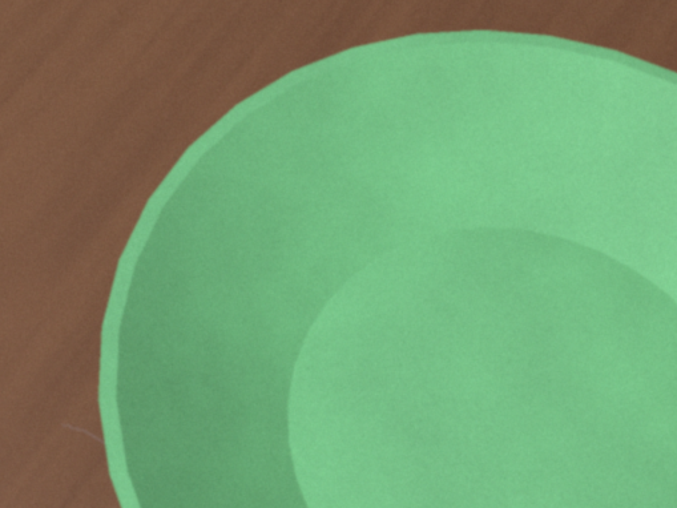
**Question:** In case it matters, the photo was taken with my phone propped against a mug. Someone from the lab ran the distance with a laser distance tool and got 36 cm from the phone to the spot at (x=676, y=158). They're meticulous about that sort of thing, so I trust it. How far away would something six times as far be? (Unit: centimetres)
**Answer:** It works out to 216 cm.

